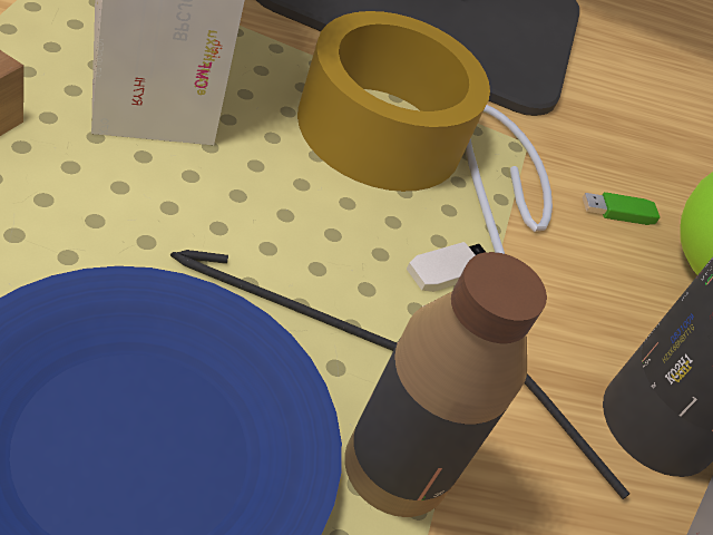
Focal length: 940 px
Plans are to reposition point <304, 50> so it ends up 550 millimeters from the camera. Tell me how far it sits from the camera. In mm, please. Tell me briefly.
592 millimeters.
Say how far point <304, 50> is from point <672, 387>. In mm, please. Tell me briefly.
Somewhere around 311 millimeters.
